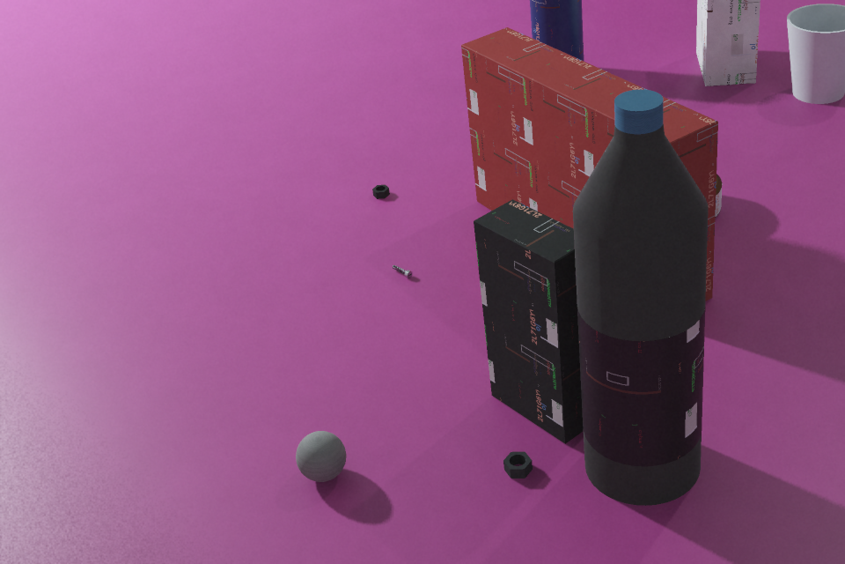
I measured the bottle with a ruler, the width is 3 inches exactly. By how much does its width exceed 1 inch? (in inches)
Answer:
2 inches.
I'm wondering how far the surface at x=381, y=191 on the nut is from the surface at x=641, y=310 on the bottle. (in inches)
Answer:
20 inches.
